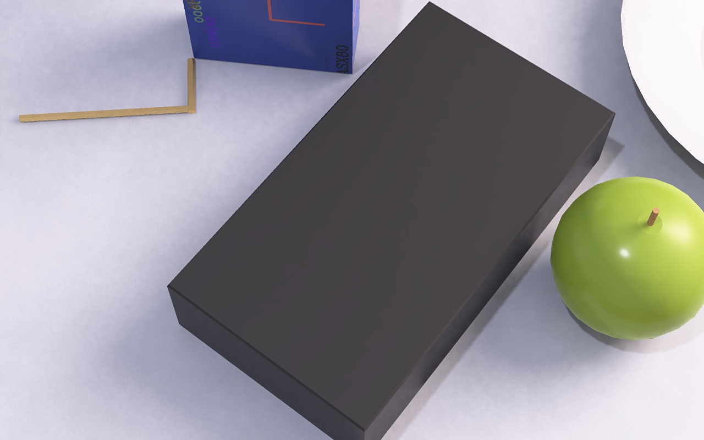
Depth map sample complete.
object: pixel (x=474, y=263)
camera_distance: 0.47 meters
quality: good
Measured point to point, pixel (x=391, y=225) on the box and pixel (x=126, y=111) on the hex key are 0.145 meters apart.
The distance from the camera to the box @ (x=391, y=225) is 0.478 meters.
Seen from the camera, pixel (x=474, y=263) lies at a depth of 0.47 meters.
